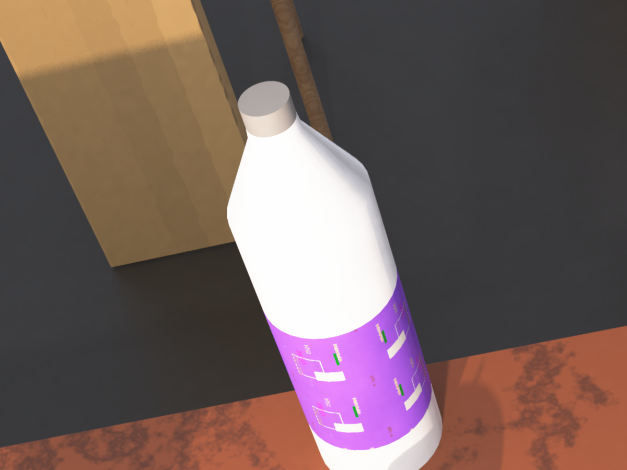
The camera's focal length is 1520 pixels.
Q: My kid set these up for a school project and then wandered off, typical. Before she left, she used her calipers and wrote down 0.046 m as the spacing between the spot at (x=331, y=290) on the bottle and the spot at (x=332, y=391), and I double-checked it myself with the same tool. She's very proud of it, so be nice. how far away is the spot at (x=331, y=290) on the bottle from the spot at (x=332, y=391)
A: 0.046 m.
